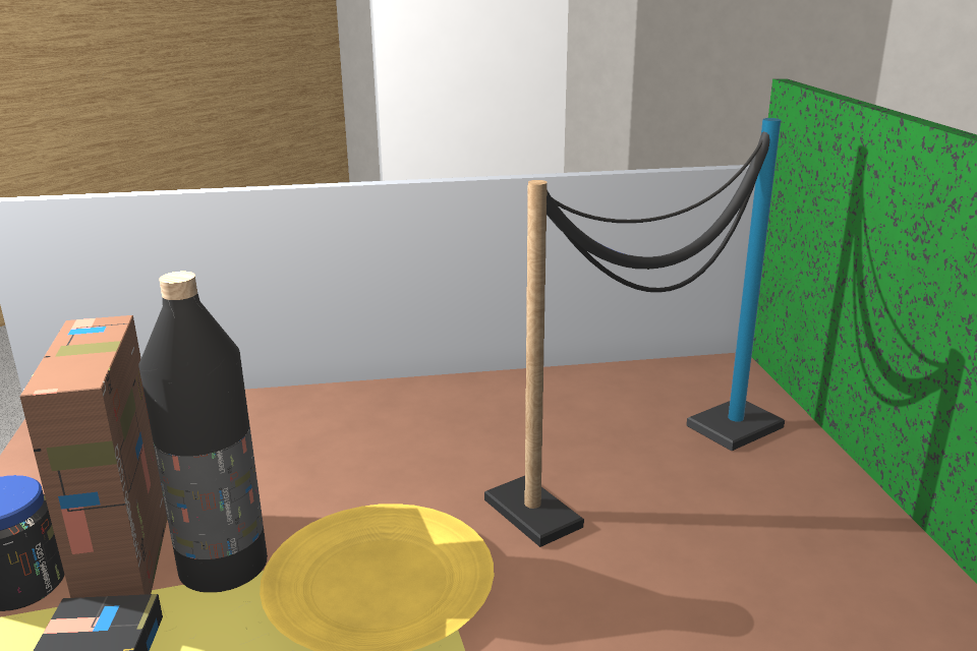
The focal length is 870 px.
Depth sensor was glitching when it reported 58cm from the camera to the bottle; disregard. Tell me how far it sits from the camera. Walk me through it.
True size ~ 8.4 cm
Edges: (152, 438), (248, 424)
Size in the image = sqrt((248 - 152)**2 + (438 - 424)**2) = 97 px
Distance = focal length * true size / size in the image = 870 * 8.4 / 97 = 75.3 cm
